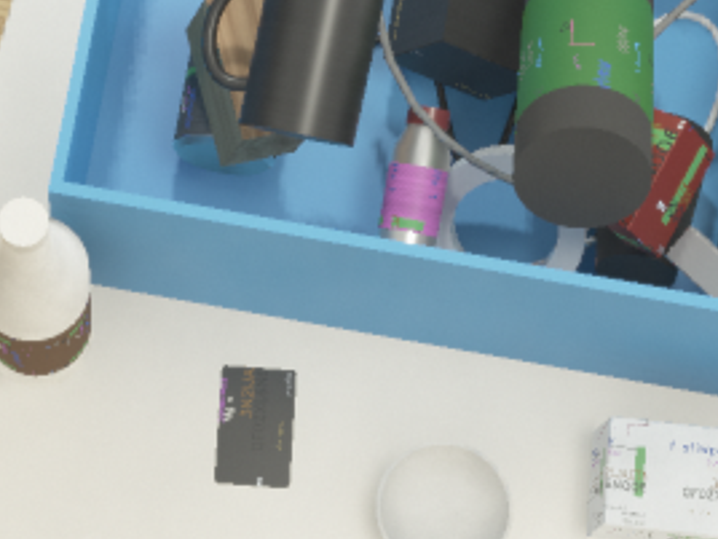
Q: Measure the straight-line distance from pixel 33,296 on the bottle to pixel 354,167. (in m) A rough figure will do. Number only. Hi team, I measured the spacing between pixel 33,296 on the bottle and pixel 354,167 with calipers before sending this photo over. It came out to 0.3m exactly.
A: 0.3
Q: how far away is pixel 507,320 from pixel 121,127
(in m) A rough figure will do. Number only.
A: 0.3
